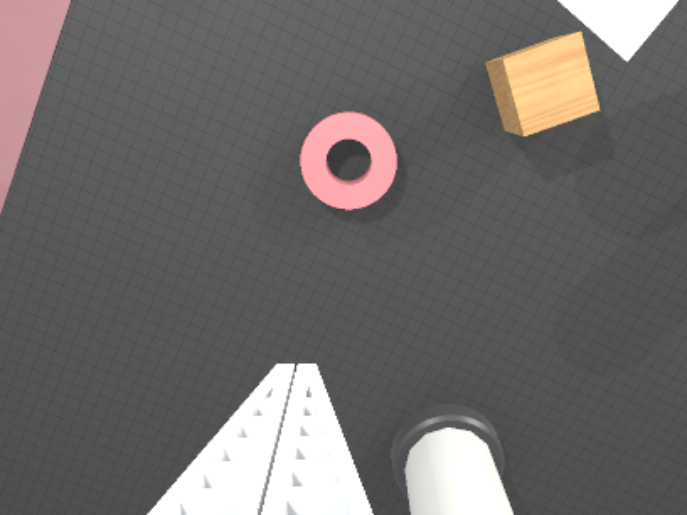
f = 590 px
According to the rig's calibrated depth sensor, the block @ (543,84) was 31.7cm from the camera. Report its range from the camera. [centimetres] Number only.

31.7

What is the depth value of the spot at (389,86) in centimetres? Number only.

36.1

